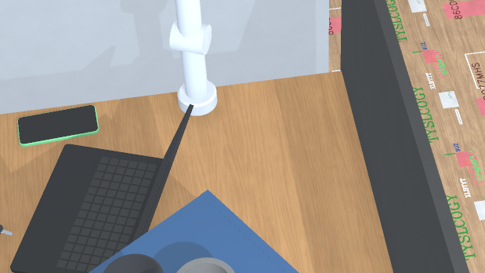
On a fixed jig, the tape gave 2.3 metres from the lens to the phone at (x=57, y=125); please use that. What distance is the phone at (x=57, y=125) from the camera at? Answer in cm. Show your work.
Distance from the camera ≈ 230.0 cm (from the question)
No estimate is needed, so the answer is 230.0 cm.
